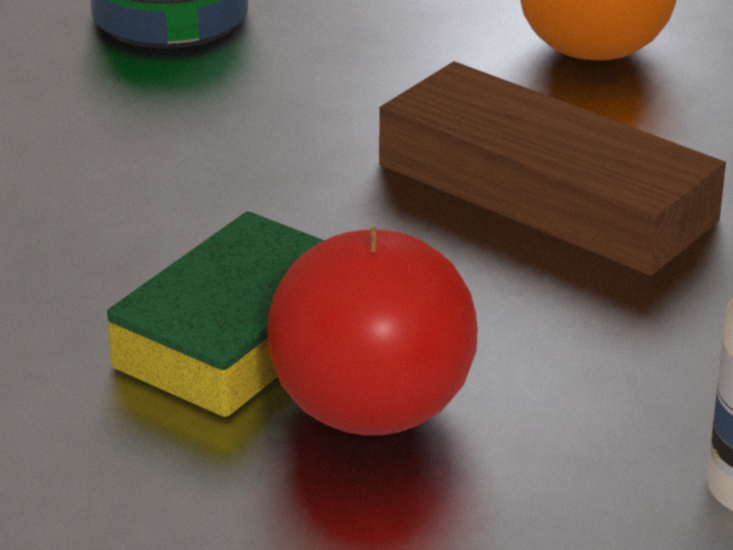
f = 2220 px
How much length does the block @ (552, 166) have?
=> 0.166 metres.
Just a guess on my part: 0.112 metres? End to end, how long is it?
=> 0.166 metres.
